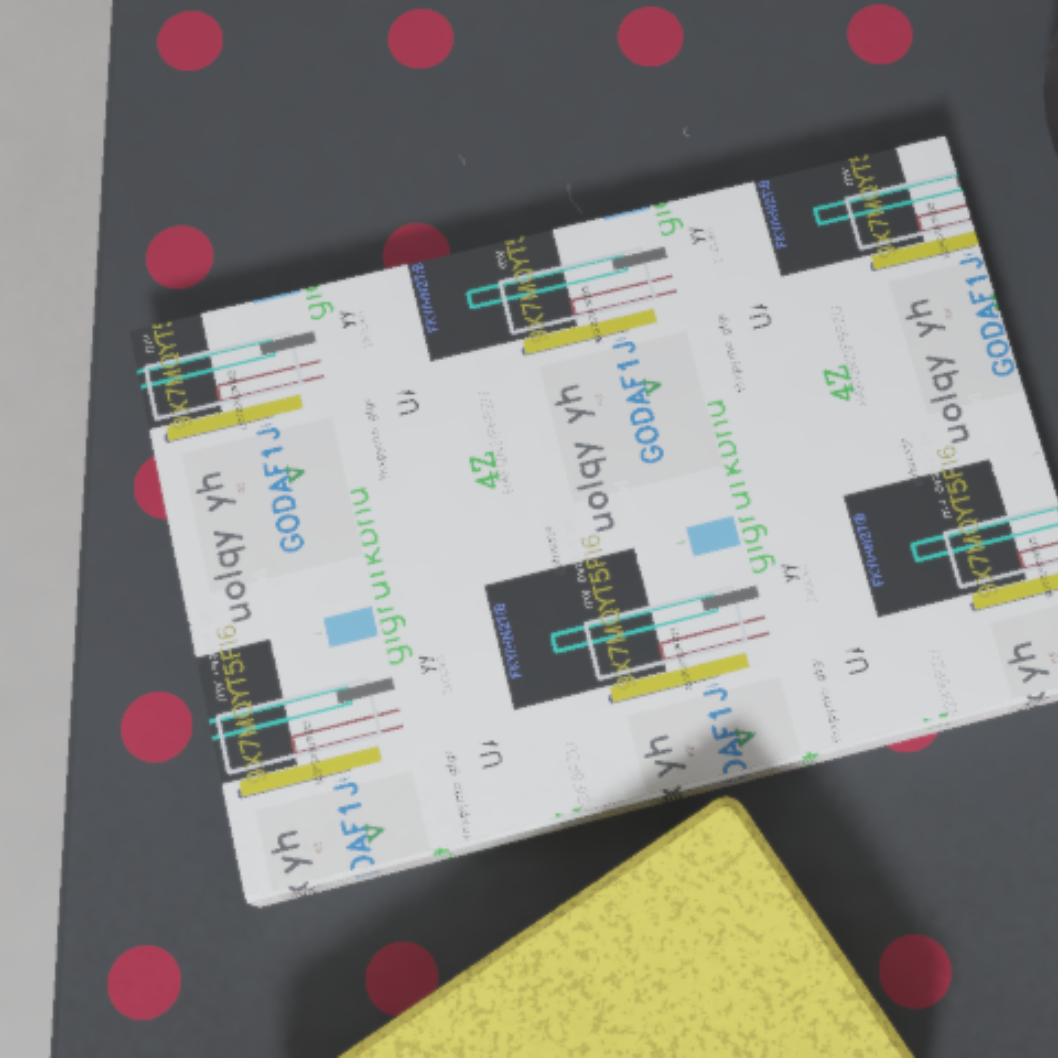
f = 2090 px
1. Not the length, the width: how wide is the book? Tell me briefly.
Around 11.9 cm, I'd say.
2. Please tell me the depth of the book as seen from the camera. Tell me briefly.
Roughly 41.7 cm.
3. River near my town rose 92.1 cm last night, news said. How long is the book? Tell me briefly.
Roughly 17.3 cm.
